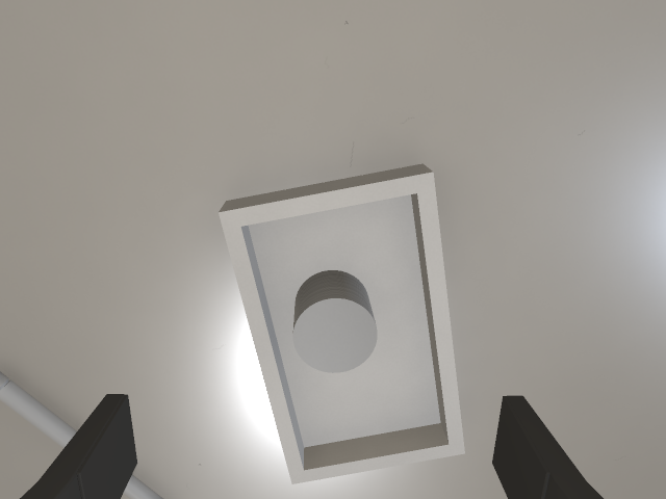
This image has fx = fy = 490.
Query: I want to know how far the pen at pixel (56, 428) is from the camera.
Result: Approximately 19.3 centimetres
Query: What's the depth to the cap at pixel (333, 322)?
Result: Approximately 15.9 centimetres
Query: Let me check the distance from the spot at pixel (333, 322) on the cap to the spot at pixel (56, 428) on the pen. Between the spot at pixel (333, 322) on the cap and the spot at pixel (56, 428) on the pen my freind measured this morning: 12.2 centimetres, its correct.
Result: 12.2 centimetres
